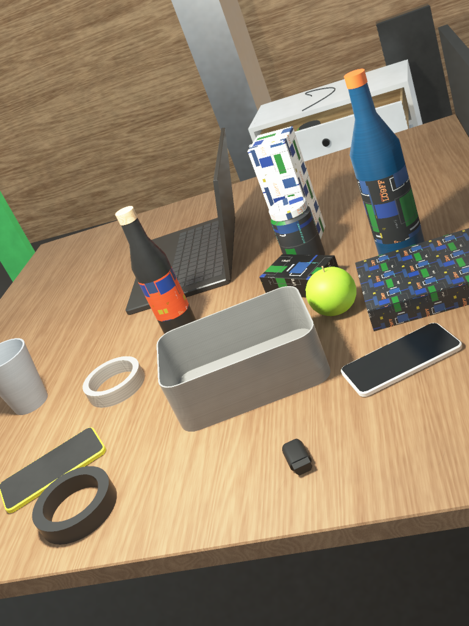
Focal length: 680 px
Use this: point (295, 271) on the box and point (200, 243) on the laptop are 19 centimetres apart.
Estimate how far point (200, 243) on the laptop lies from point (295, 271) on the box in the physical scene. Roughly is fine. From point (295, 271) on the box to point (200, 243) on the laptop it is 19 centimetres.
